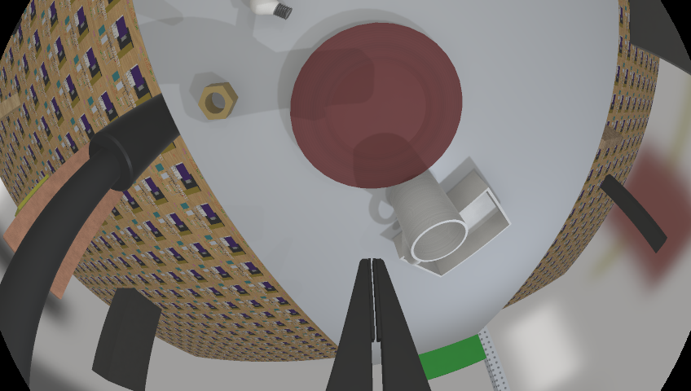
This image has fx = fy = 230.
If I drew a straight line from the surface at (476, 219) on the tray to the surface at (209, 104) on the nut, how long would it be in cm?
Around 40.3 centimeters.
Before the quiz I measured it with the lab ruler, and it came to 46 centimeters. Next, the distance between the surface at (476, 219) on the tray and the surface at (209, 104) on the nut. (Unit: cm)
46 centimeters.
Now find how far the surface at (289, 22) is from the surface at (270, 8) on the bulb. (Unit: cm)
Around 2.9 centimeters.
